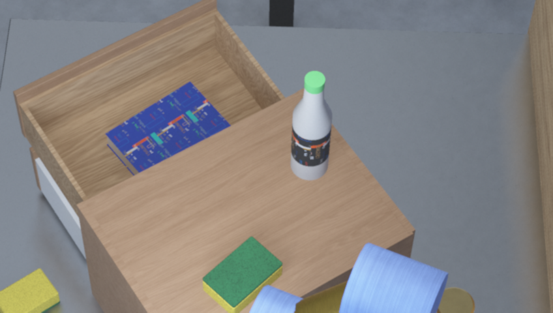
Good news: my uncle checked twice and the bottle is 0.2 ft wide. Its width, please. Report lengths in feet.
0.2 ft.

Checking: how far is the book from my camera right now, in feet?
9 ft.

